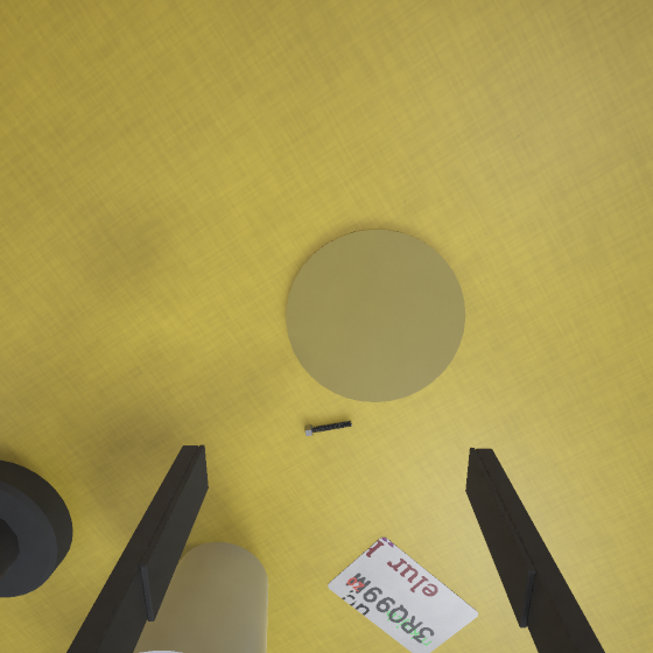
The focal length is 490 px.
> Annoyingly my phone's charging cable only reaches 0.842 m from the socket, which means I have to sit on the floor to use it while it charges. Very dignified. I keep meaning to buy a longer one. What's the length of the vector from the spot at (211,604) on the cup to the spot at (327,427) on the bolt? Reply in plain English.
In the real scene, the spot at (211,604) on the cup and the spot at (327,427) on the bolt are separated by 0.11 m, point to point.
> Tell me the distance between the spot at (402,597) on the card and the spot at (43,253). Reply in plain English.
The distance from the spot at (402,597) on the card to the spot at (43,253) is 0.301 m.
